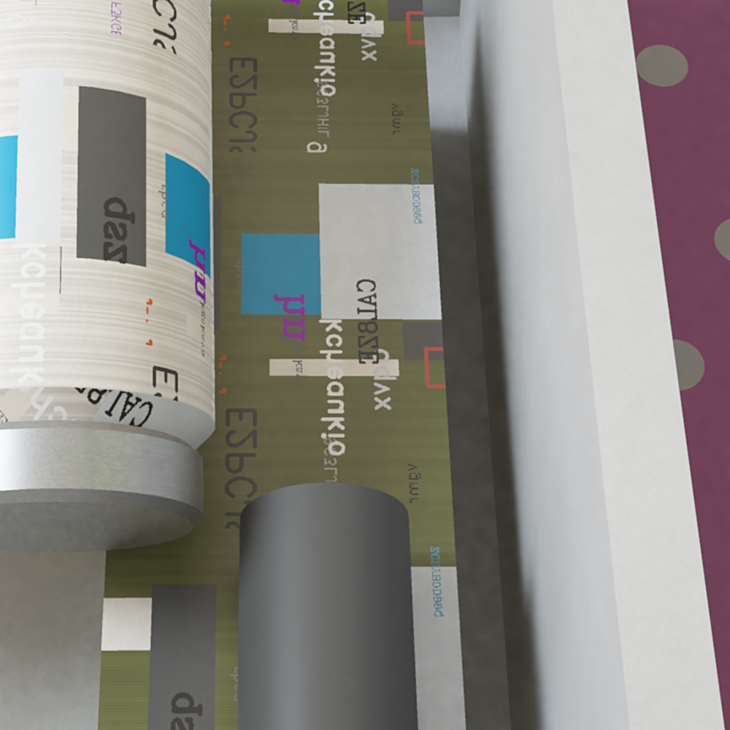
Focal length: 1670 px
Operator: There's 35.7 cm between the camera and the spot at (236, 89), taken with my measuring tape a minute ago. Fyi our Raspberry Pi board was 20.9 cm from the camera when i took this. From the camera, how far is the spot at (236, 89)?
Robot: 35.7 cm
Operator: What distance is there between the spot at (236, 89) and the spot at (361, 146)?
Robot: 3 cm
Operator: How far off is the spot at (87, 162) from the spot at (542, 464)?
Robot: 9.3 cm
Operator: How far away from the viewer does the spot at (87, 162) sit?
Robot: 27.5 cm
